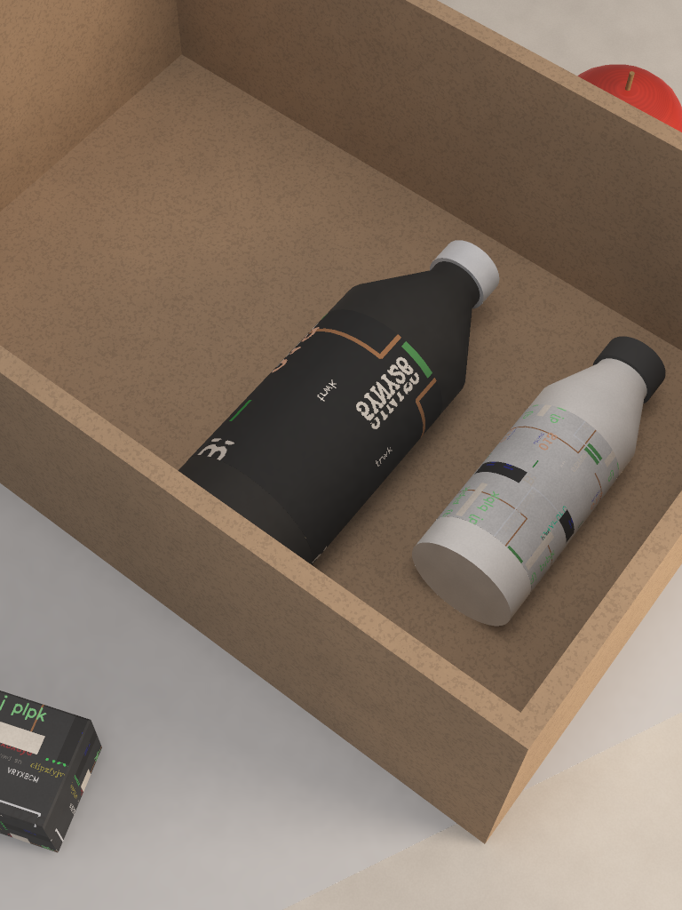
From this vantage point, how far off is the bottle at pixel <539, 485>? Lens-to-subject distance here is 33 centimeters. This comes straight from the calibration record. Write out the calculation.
Depth ≈ 33.0 cm (from the question)
So the depth is 33.0 cm.
